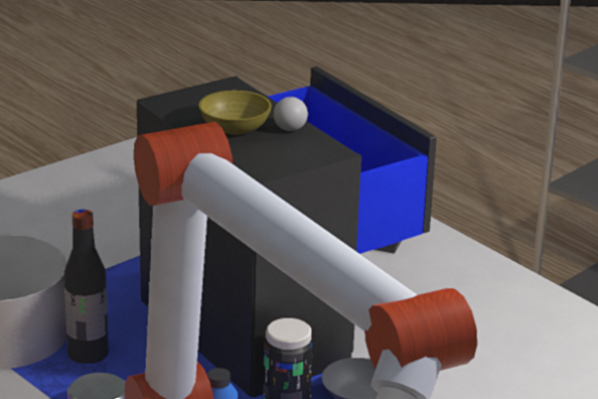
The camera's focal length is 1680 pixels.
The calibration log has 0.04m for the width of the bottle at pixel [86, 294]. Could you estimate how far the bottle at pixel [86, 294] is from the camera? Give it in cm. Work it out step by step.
Real size = 4.0 cm (as stated)
Opposite edges: (64, 287), (105, 285)
Size in pixels = √((105 − 64)² + (287 − 285)²) = 41 px
Distance = focal length × real size ÷ size in pixels = 1680 × 4.0 ÷ 41 = 163.9 cm
